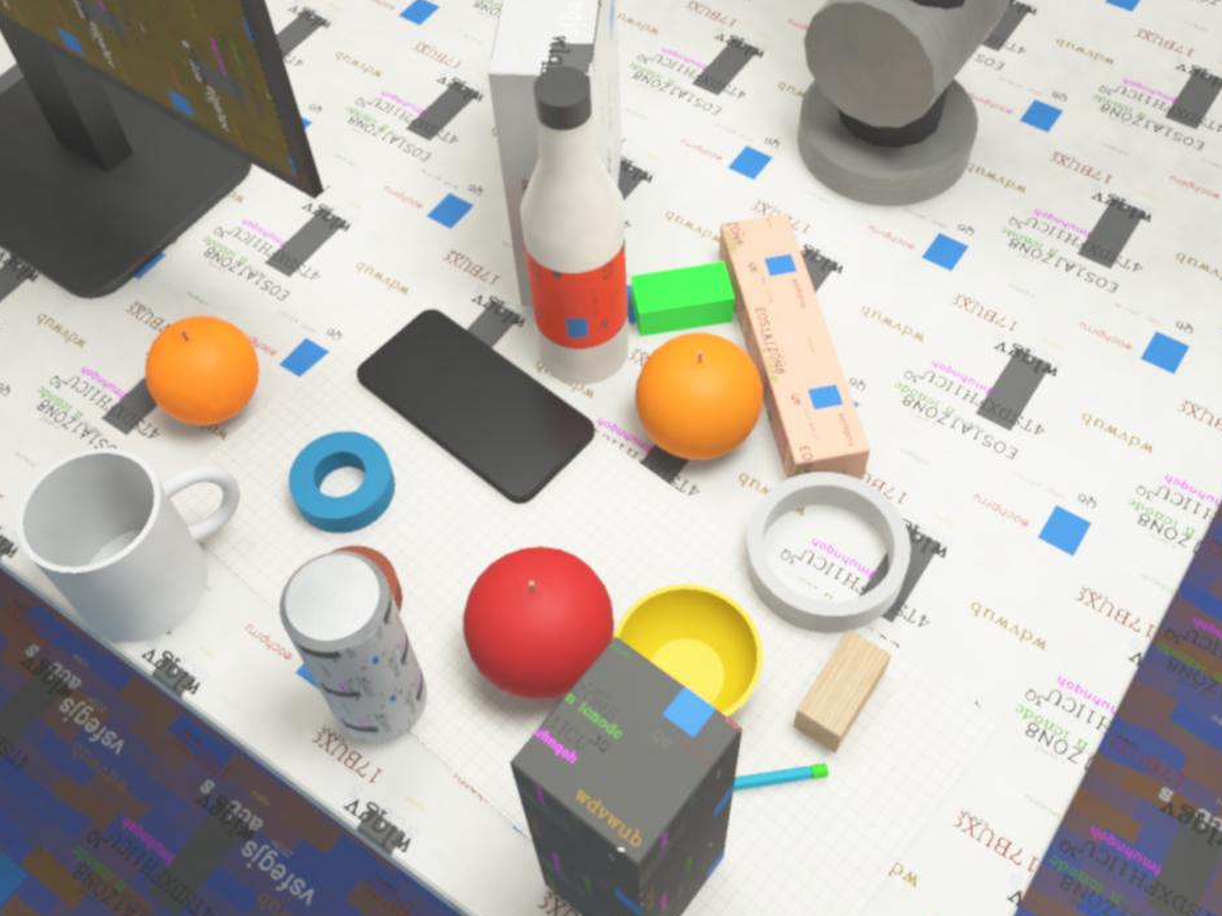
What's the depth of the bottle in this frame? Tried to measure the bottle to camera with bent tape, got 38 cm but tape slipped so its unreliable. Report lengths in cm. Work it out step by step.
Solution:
Physical size ≈ 5.8 cm
Edge pixels: (523, 227), (624, 223)
Apparent size = sqrt((624 - 523)^2 + (227 - 223)^2) = 101 px
Focal length ≈ 1320 px
Distance from the camera = focal length * physical size / apparent size = 1320 * 5.8 / 101 = 75.8 cm
